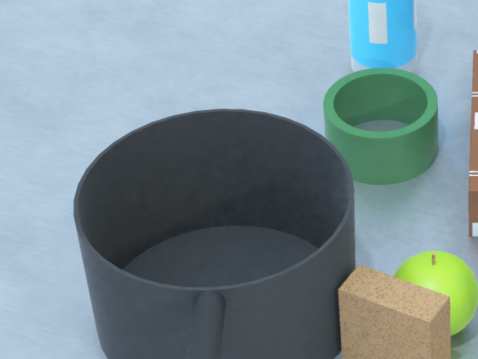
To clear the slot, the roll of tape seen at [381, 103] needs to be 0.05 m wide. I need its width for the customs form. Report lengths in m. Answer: Approx. 0.09 m.
